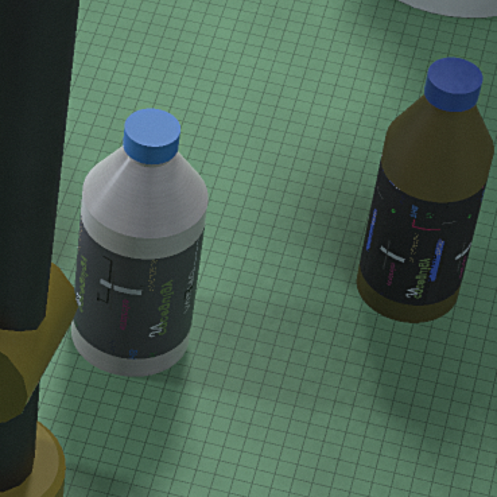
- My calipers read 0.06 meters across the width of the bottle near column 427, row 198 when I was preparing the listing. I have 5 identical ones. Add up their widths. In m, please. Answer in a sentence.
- It works out to 0.3 meters.
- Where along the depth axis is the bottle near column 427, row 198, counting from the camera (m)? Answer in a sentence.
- It's 1.42 meters away.
